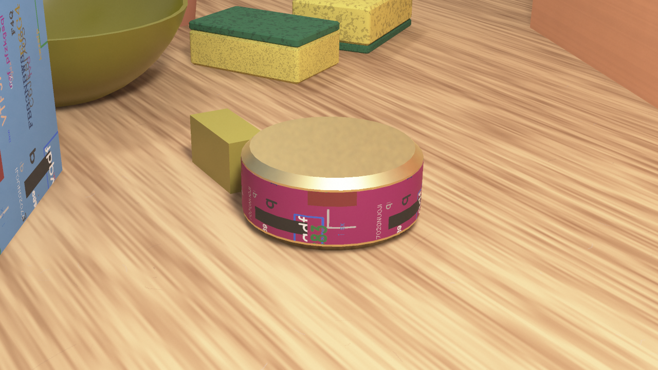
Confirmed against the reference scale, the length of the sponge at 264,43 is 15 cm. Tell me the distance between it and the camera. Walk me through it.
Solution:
Actual size ~ 15.0 cm (as stated)
Endpoints: (189, 33), (338, 56)
Size in pixels = sqrt((338 - 189)**2 + (56 - 33)**2) = 151 px
Focal length ~ 890 px
Depth = focal length * actual size / size in pixels = 890 * 15.0 / 151 = 88.4 cm
